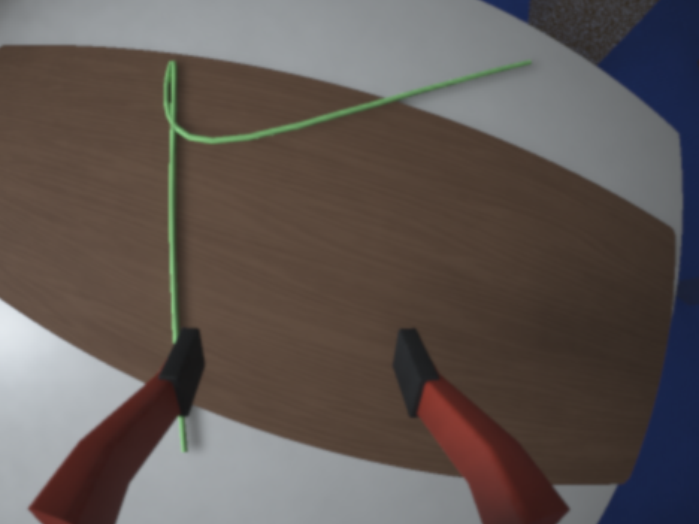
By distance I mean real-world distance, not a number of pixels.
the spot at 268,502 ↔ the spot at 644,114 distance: 17.2 inches
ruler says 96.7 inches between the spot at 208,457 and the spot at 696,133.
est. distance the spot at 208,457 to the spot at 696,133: 96.7 inches
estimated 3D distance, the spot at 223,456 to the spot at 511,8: 70.9 inches
